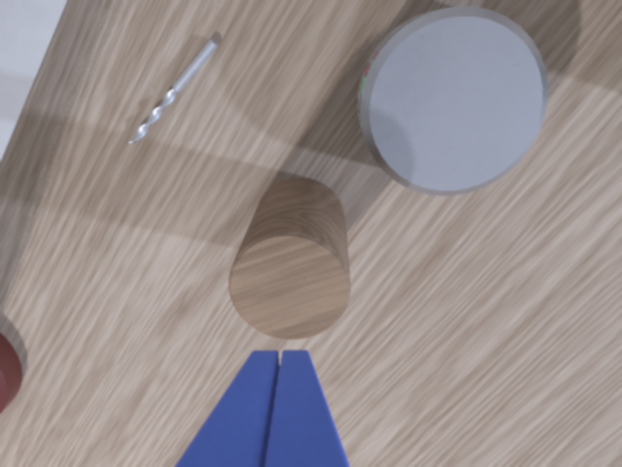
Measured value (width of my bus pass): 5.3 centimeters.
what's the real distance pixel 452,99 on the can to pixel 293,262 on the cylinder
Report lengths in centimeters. 10.2 centimeters.
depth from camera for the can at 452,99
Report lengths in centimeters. 21.6 centimeters.
